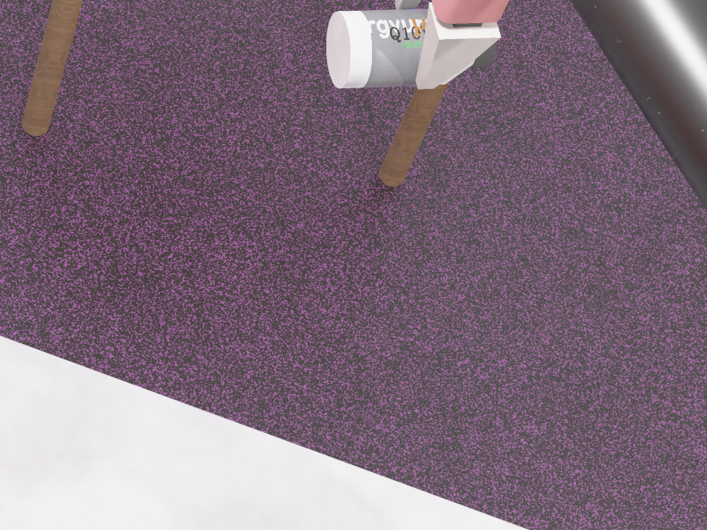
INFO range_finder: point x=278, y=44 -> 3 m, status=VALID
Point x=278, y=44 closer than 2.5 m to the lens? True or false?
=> false
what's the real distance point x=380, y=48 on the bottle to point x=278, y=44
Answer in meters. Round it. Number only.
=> 1.2
